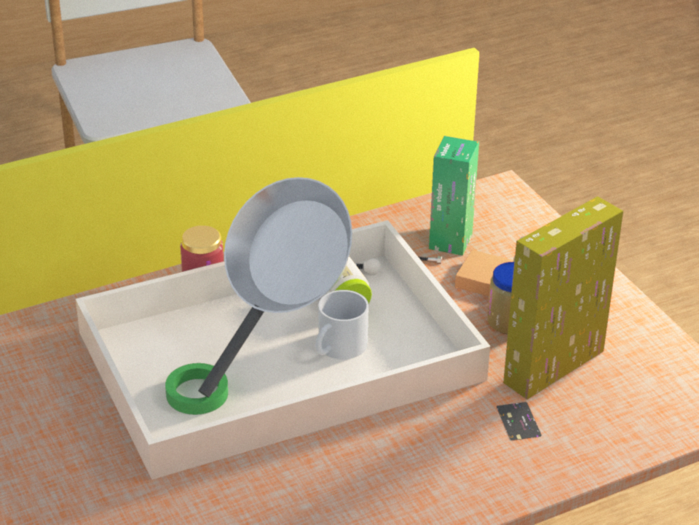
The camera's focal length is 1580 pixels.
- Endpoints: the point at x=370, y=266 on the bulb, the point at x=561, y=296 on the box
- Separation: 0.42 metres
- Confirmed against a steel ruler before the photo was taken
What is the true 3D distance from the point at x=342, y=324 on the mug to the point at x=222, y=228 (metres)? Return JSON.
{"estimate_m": 0.53}
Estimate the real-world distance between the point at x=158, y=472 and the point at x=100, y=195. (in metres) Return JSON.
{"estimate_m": 0.65}
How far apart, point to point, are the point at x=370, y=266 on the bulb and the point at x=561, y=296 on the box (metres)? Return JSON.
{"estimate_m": 0.42}
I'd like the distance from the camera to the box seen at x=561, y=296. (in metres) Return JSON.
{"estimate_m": 2.36}
